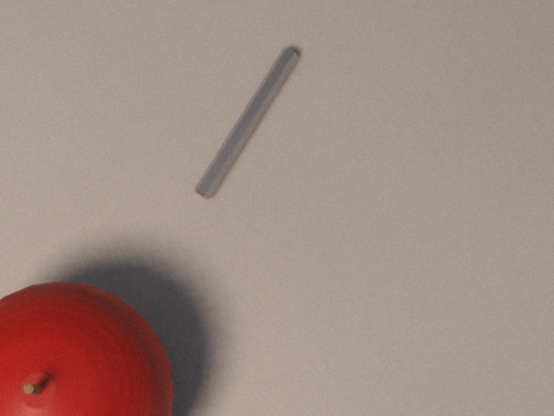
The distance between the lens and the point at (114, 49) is 35.2 centimetres.
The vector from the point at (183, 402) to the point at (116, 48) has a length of 11.4 centimetres.
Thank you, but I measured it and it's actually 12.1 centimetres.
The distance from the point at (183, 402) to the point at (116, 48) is 12.1 centimetres.
